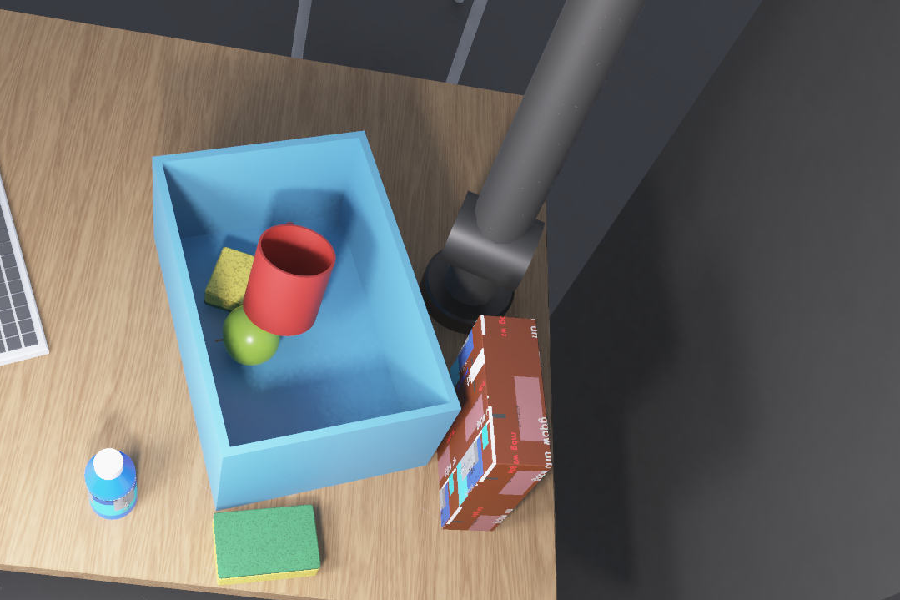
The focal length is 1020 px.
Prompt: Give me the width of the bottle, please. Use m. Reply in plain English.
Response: Around 0.051 m, I'd say.

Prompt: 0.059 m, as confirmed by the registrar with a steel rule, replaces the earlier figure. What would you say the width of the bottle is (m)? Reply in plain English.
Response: 0.059 m wide.

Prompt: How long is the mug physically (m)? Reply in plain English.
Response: 0.152 m.

